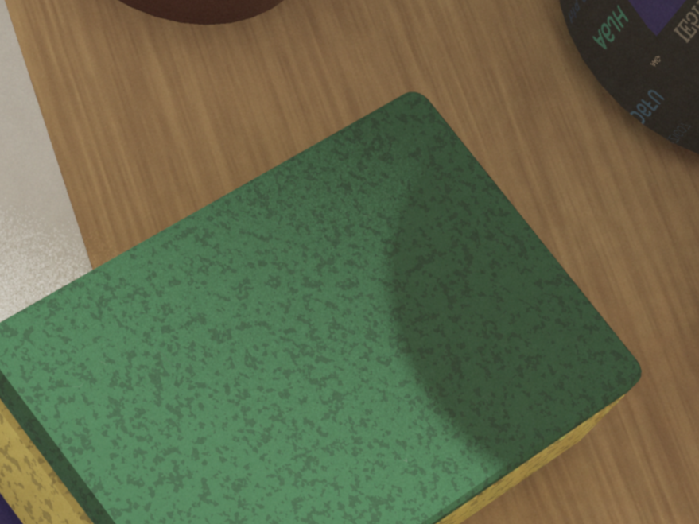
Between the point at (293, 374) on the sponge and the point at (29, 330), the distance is 5.1cm.
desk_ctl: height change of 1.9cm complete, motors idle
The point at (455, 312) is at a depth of 56.4cm.
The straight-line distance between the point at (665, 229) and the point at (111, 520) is 16.6cm.
